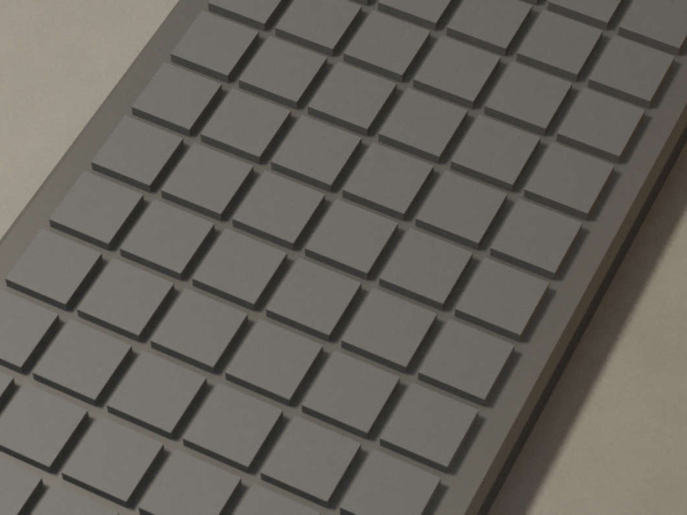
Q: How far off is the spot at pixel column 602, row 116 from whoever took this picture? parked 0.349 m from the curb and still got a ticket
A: 0.524 m from the camera.
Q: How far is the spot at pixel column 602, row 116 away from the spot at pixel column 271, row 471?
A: That's roughly 0.125 m.
